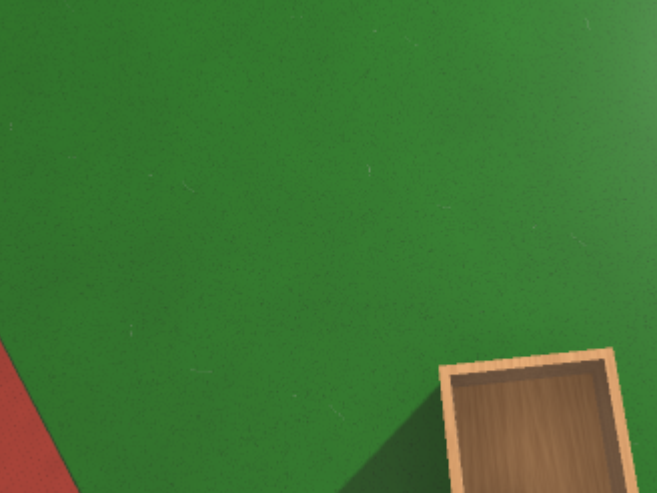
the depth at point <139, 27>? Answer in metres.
The depth is 0.49 m.
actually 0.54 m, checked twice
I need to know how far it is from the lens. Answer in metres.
Depth: 0.54 m.
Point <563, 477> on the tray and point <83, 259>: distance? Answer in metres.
It comes to 0.32 m.
